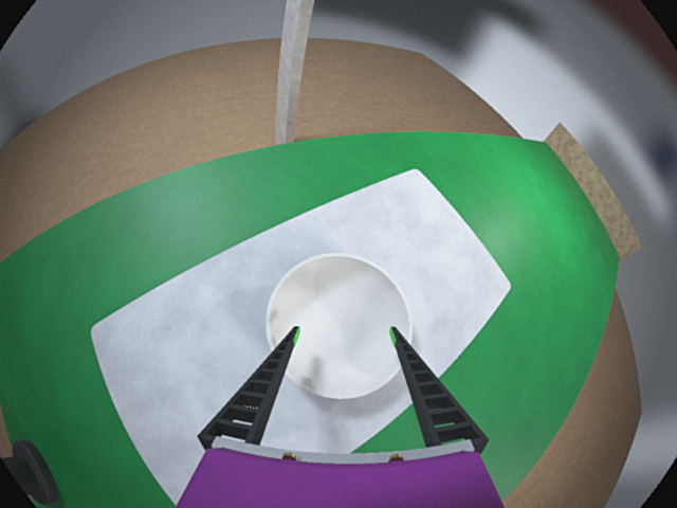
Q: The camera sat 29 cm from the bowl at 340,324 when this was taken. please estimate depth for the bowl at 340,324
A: 29 cm
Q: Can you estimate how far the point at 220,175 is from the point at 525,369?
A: 62.7 cm
